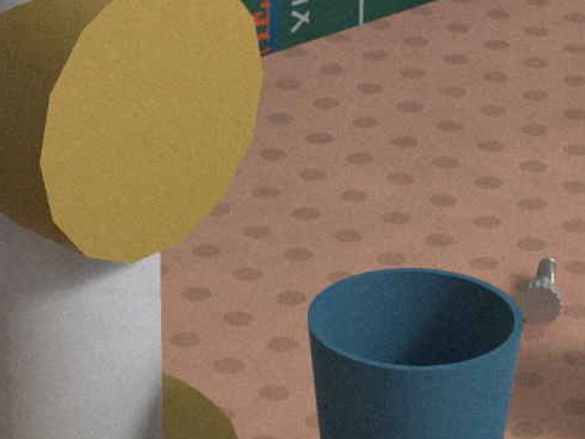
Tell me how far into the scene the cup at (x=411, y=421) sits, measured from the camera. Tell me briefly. Maybe 1017 mm.
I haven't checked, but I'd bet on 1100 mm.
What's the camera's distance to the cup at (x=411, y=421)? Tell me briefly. Roughly 1017 mm.
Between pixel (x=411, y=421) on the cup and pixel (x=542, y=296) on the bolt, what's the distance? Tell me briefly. ~251 mm
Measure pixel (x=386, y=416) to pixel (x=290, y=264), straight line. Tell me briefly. That's roughly 300 mm.
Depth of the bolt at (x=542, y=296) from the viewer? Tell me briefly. 1257 mm, roughly.
